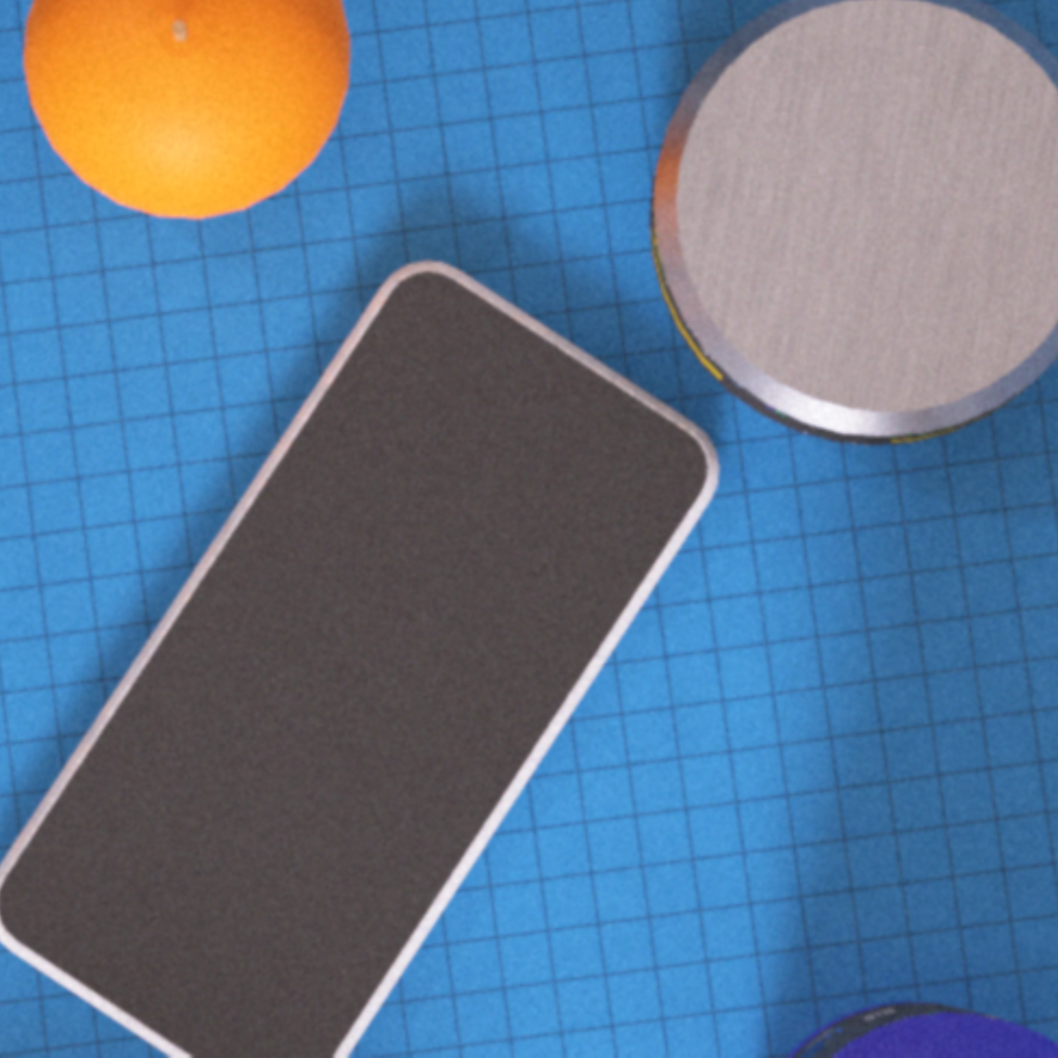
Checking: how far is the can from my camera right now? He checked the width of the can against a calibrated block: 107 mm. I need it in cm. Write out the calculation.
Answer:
Actual size ~ 10.7 cm (from the question)
Edge pixels: (714, 376), (1044, 47)
Size in pixels = sqrt((1044 - 714)**2 + (376 - 47)**2) = 466 px
Focal length ~ 6390 px
Depth = focal length * actual size / size in pixels = 6390 * 10.7 / 466 = 146.7 cm
